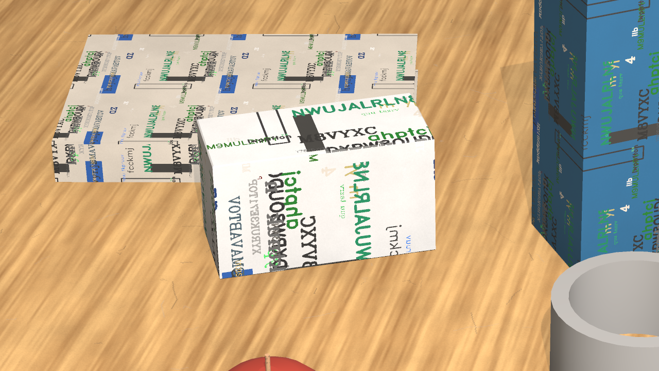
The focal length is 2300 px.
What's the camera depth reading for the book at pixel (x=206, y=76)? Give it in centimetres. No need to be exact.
151
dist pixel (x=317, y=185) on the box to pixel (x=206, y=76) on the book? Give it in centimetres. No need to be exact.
21
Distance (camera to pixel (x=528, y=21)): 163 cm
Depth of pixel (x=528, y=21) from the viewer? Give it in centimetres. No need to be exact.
163
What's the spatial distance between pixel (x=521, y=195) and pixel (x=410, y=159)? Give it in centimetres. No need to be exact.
11
